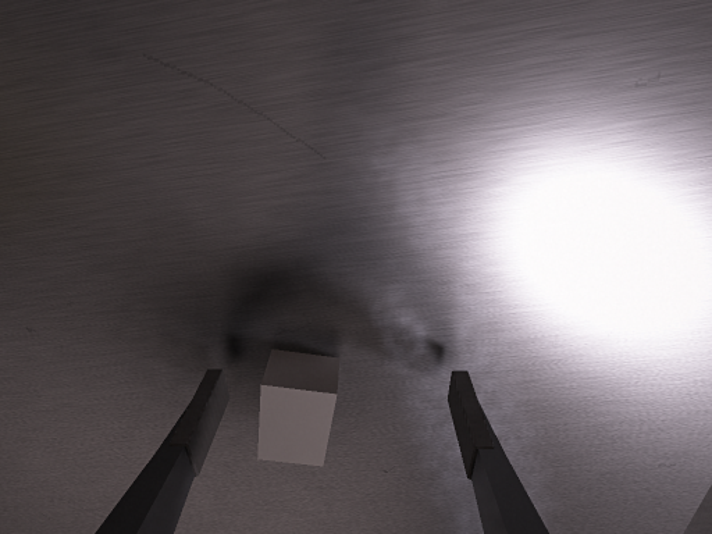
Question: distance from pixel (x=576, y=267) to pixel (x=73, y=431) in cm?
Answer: 22.8 centimeters.

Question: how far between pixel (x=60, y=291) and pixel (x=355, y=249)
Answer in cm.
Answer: 10.9 centimeters.

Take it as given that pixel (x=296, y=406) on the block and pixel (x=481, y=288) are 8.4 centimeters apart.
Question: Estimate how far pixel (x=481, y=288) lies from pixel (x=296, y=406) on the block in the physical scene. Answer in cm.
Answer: 8.4 centimeters.

